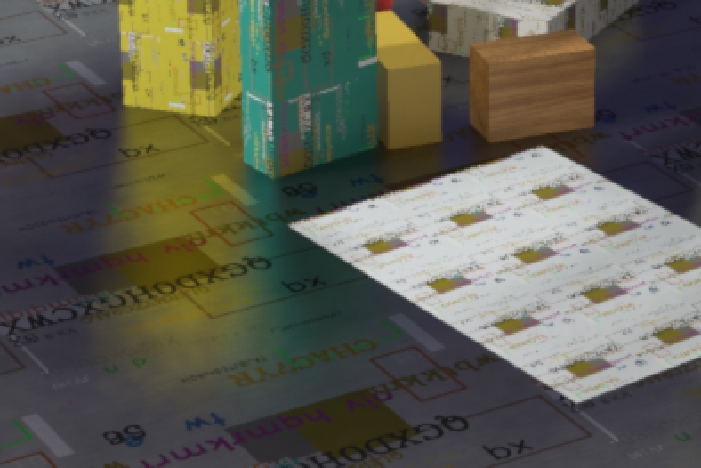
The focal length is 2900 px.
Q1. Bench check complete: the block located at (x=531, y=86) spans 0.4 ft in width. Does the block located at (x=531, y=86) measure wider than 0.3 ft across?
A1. yes

